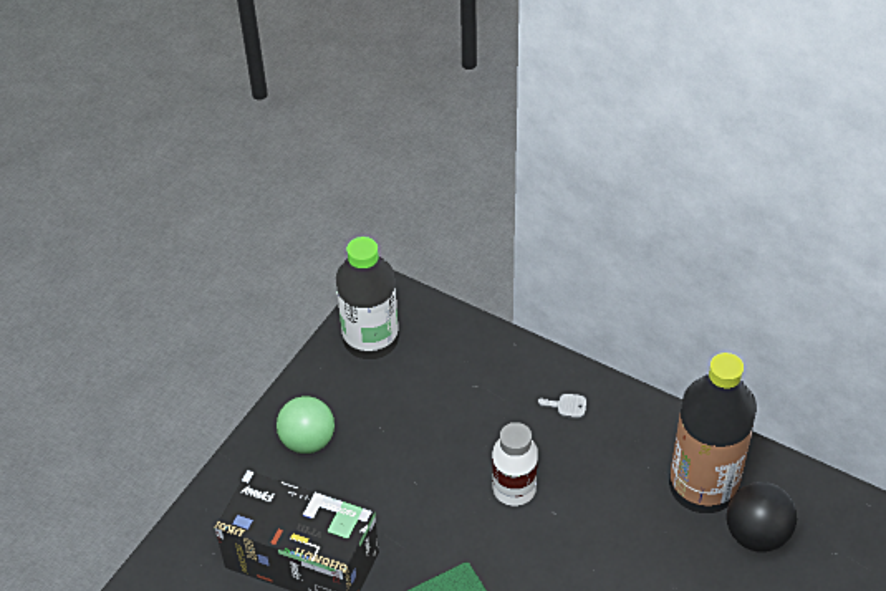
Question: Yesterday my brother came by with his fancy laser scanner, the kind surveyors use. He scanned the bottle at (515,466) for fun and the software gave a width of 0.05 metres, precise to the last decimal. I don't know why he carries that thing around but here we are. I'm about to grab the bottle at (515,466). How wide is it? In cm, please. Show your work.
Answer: True size ≈ 5.0 cm (given)
There's nothing to calculate: the width is 5.0 cm.
